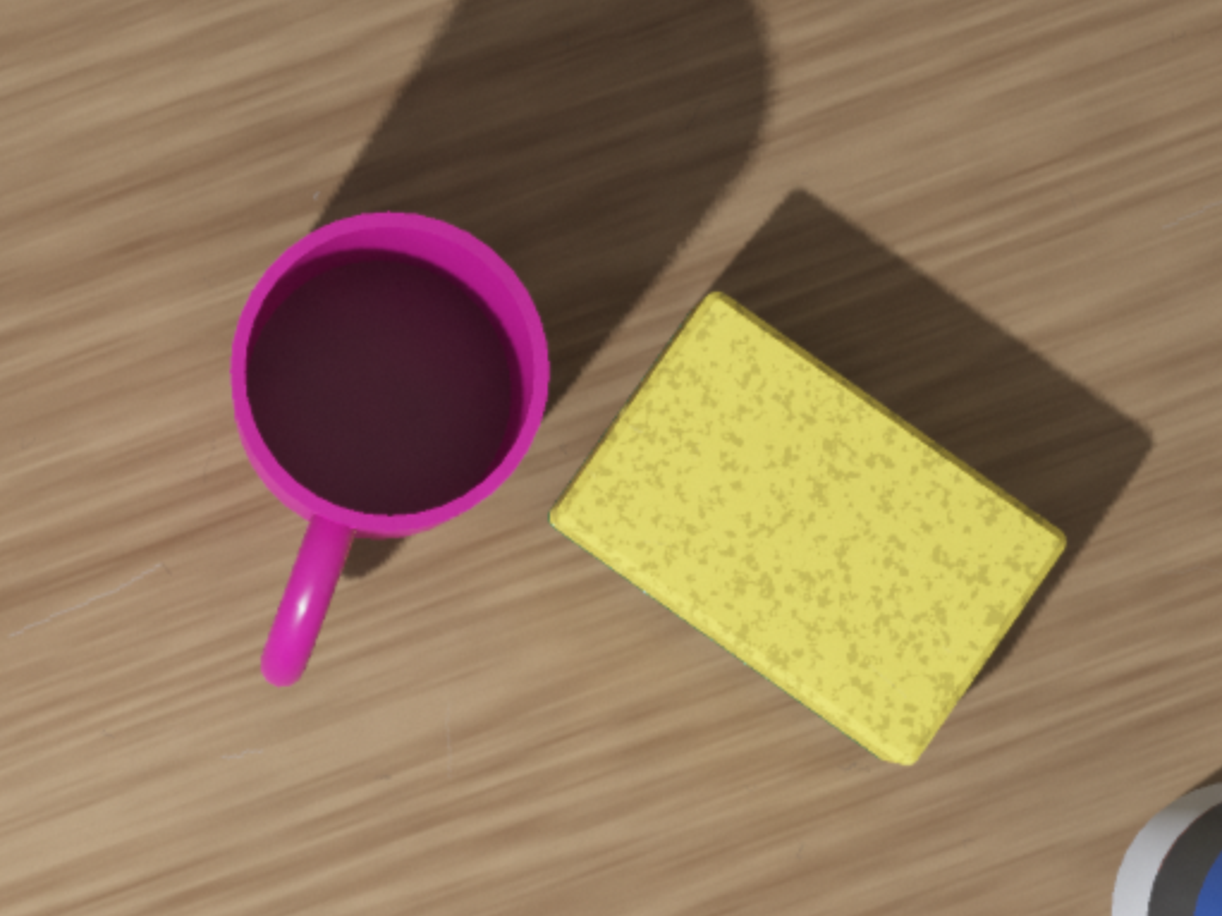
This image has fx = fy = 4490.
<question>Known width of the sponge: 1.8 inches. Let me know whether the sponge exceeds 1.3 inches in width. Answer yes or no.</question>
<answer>Yes.</answer>
